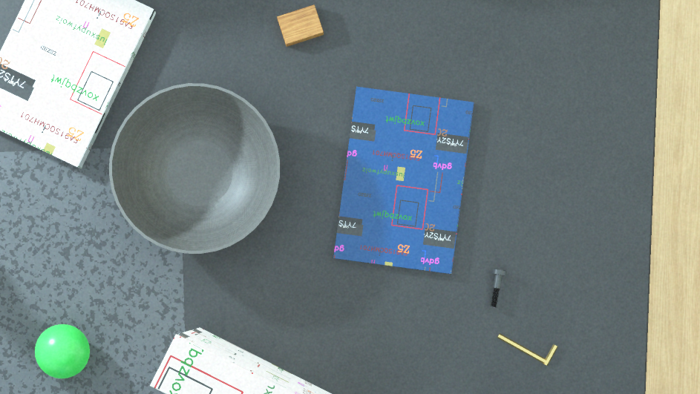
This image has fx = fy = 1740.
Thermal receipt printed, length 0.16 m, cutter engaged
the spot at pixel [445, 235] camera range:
1.8 m
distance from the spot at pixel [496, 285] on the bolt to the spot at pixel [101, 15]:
0.5 m
